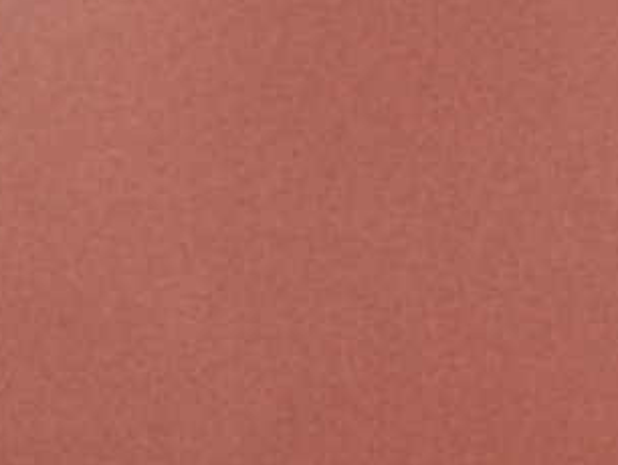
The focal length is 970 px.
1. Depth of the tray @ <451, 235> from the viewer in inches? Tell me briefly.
Estimated at 5.9 inches.
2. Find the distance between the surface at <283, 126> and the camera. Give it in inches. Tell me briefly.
Around 5.6 inches.
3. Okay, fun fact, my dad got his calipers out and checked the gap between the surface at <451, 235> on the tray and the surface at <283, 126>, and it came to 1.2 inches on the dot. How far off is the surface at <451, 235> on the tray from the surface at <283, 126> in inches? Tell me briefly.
Based on your figure, 1.2 inches.
